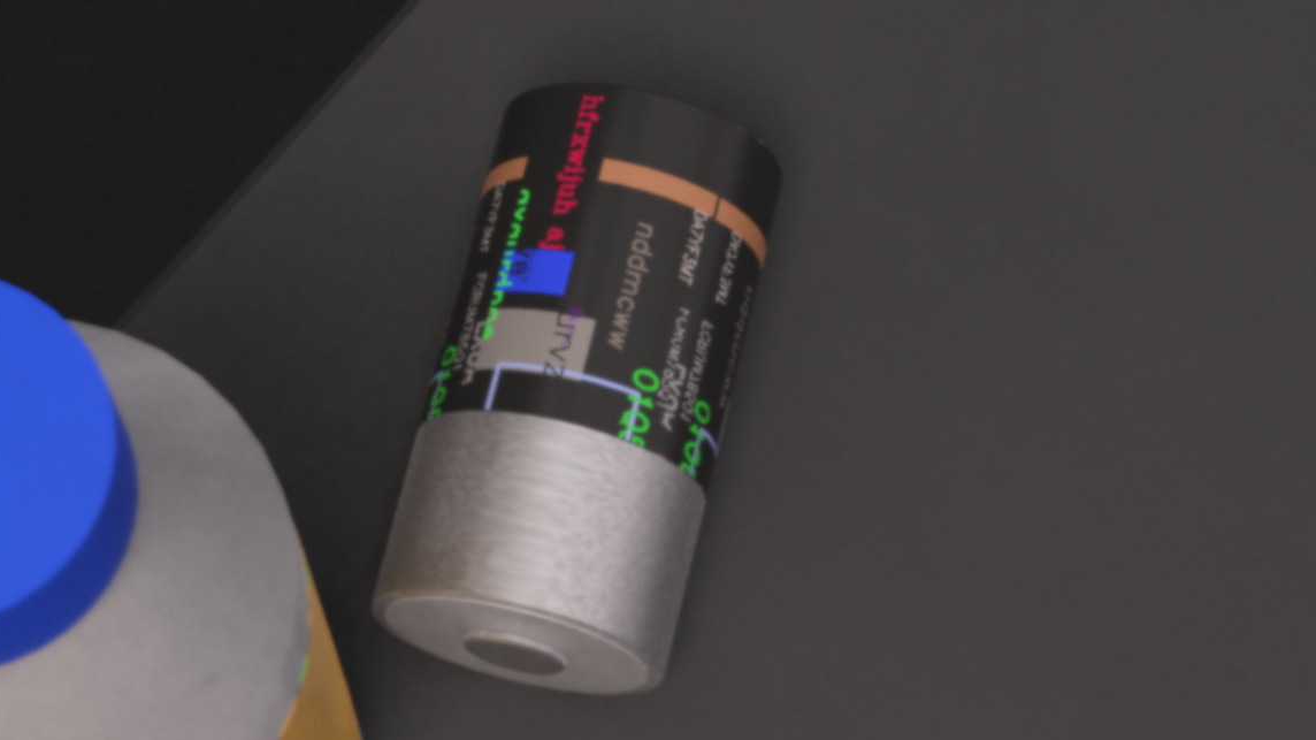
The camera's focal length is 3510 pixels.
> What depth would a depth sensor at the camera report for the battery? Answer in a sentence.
It's 377 mm away.
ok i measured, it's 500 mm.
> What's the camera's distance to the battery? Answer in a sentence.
The depth is 500 mm.
